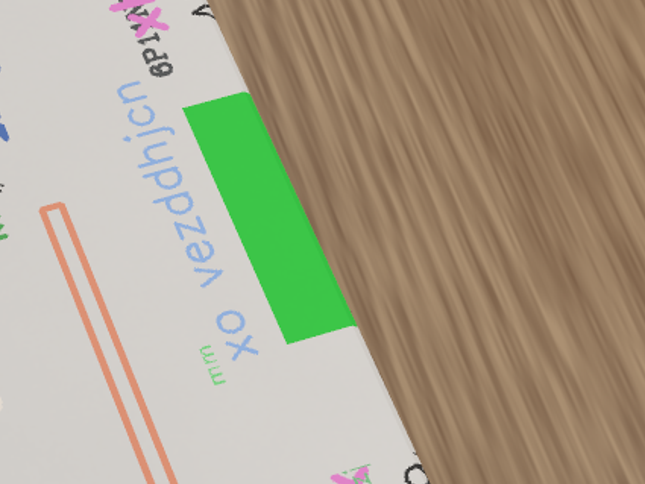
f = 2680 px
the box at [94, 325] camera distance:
306 millimeters
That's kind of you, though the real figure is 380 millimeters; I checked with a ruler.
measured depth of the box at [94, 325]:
380 millimeters
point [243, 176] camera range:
396 millimeters
